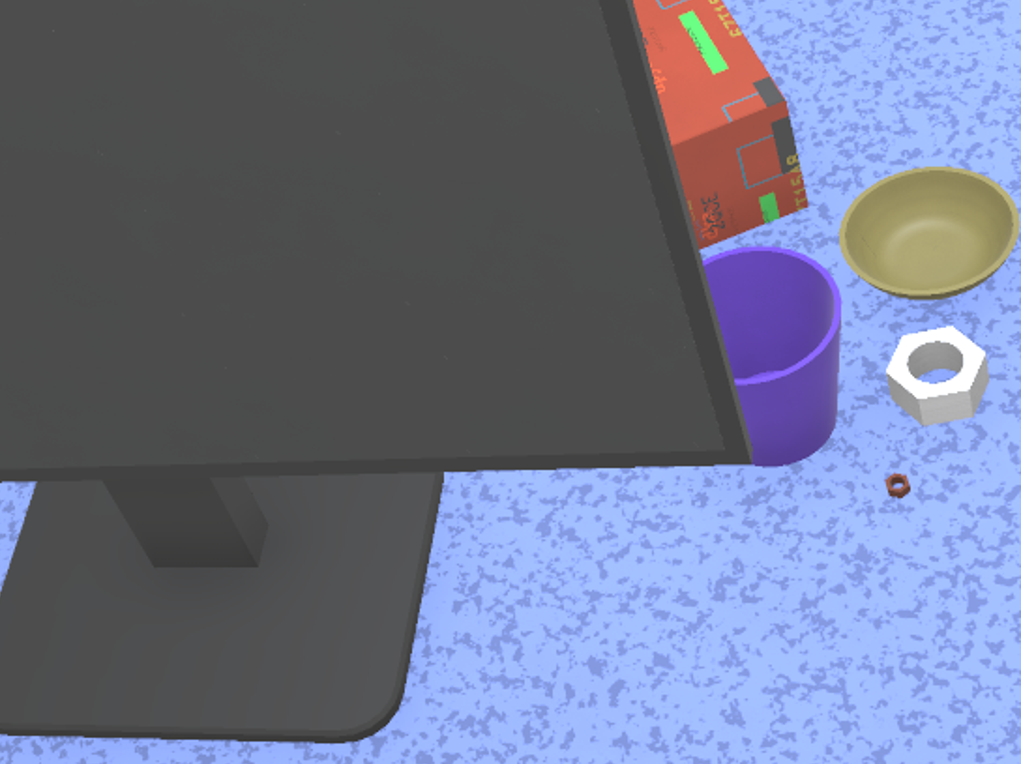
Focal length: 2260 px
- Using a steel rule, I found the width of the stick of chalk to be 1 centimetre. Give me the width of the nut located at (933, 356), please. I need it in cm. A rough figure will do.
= 4
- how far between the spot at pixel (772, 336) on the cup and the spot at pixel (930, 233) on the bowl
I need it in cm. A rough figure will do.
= 11
